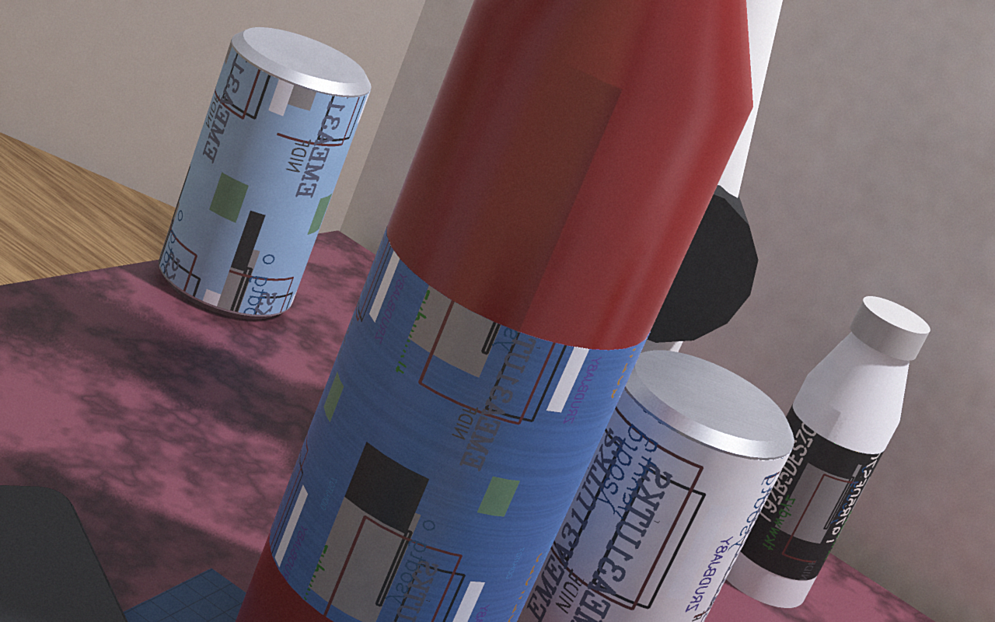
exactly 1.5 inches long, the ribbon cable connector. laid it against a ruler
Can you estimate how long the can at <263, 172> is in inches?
approximately 5.3 inches
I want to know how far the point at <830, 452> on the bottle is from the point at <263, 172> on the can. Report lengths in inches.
approximately 10.8 inches
